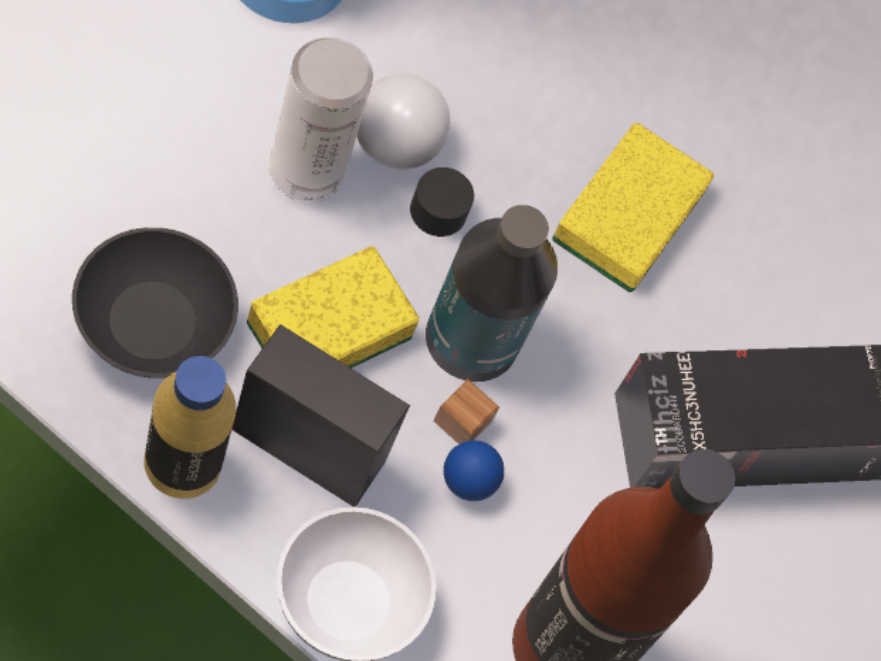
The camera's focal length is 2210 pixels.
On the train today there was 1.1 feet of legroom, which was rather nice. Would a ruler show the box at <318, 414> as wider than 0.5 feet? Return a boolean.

false

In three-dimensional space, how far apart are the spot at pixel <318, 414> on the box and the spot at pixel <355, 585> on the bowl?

0.4 feet

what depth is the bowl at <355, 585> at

4.6 feet

